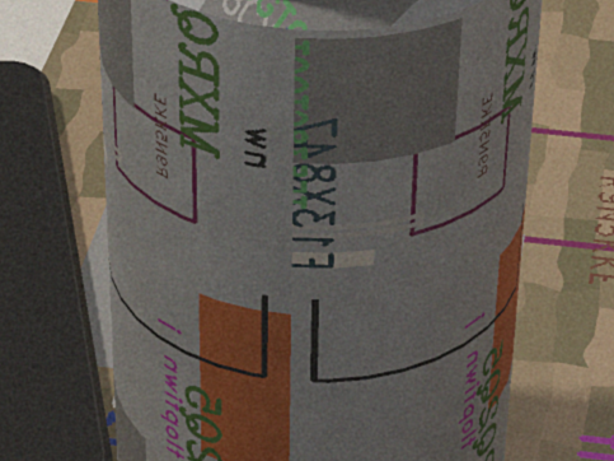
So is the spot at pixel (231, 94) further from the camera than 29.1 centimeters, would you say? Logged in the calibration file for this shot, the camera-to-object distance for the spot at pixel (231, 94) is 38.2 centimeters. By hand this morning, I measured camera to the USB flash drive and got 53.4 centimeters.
Yes.
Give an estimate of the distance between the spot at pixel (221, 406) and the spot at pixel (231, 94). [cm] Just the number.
6.5
